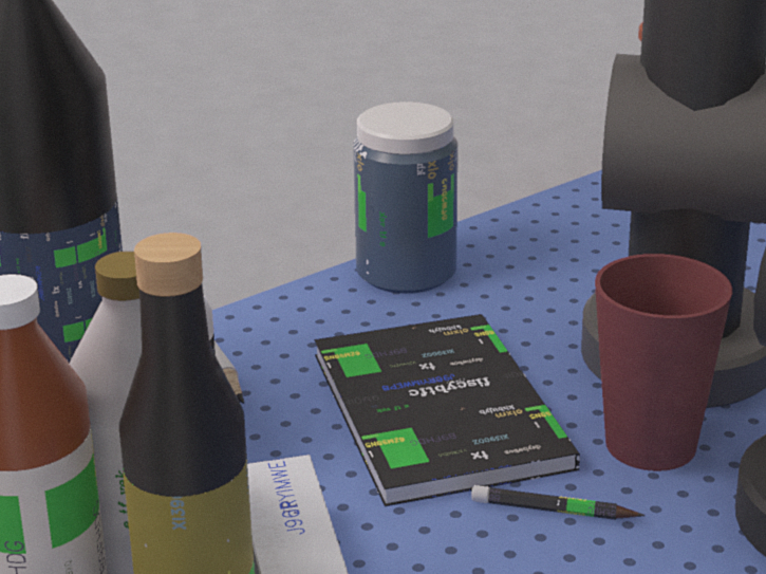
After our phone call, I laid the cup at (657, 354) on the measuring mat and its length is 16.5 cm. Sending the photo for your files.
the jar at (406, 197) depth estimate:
133.3 cm.
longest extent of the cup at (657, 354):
16.5 cm.
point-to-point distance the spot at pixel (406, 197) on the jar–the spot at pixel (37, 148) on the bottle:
39.6 cm.
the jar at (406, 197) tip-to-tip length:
17.9 cm.
